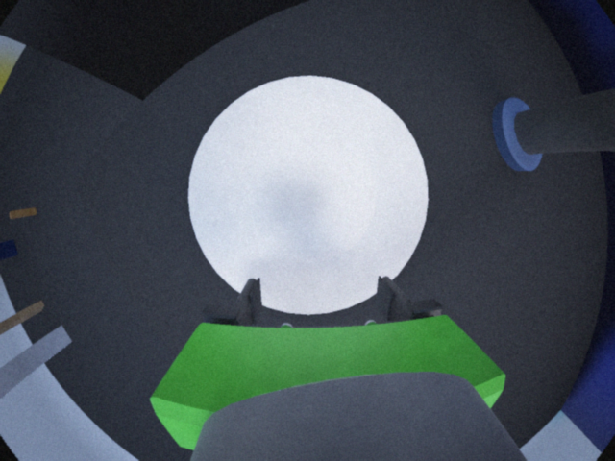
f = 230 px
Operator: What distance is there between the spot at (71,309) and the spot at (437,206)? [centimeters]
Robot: 242.8 centimetres
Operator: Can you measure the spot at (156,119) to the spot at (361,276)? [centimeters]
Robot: 24.9 centimetres
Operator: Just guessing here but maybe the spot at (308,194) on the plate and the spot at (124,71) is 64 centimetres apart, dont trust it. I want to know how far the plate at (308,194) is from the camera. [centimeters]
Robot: 18.8 centimetres
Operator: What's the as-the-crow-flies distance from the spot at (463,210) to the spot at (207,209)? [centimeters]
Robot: 24.3 centimetres
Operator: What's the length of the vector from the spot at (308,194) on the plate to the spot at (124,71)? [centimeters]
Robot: 58.5 centimetres
